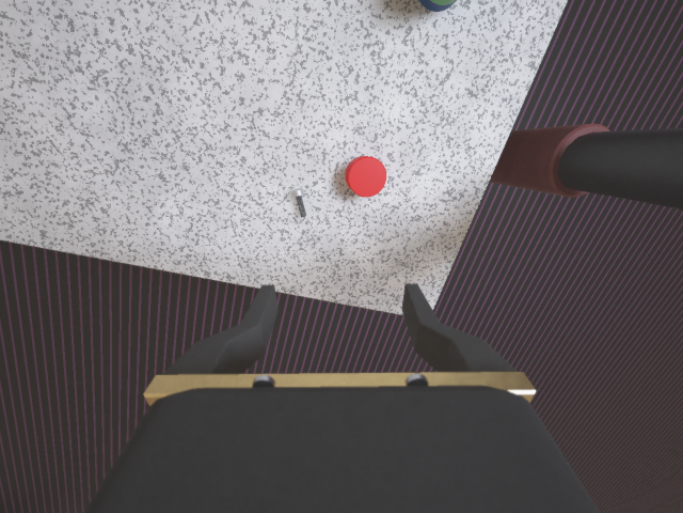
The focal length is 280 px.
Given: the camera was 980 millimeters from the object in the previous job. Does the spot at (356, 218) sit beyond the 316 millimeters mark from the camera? yes
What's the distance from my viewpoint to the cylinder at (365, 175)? 325 millimeters
